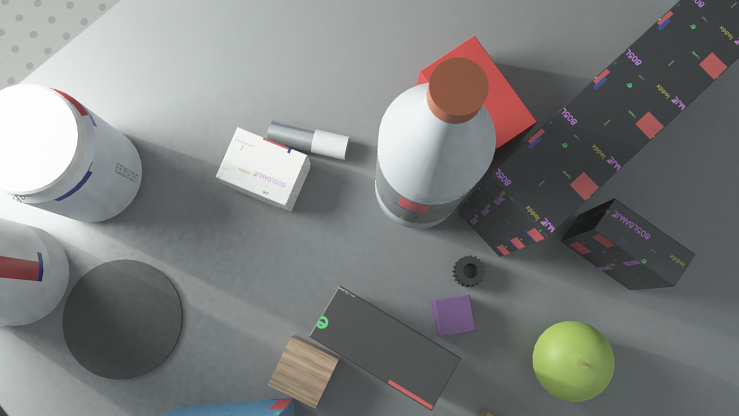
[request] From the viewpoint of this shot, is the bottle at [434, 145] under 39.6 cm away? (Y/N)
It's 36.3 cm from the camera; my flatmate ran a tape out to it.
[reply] Y
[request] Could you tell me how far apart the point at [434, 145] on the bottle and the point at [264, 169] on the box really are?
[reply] roughly 19 cm
